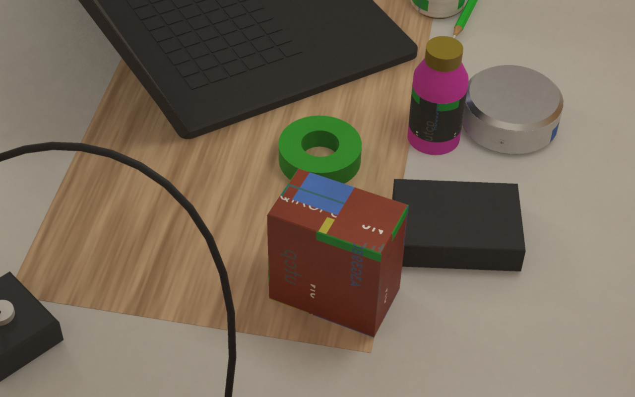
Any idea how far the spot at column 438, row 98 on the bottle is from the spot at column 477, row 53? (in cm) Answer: approx. 16.2 cm
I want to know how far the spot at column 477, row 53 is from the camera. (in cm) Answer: approx. 104.7 cm
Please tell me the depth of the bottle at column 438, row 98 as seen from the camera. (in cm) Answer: approx. 90.4 cm
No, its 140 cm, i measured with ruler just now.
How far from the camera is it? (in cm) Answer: 140 cm
